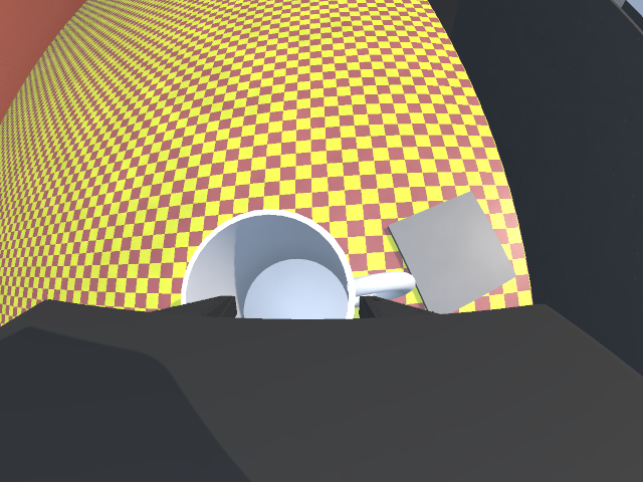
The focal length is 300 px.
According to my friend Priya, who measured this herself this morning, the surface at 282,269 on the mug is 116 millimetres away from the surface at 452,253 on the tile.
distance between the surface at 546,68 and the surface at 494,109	252 millimetres
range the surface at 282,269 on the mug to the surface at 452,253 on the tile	116 millimetres
